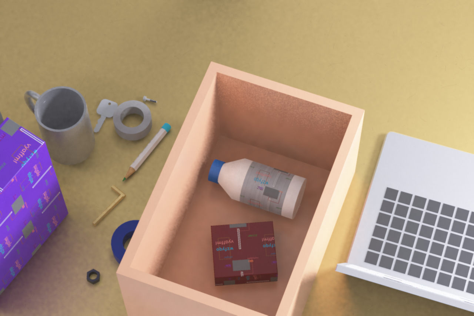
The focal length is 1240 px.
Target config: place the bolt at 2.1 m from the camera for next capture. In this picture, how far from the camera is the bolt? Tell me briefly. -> Maybe 1.7 m.
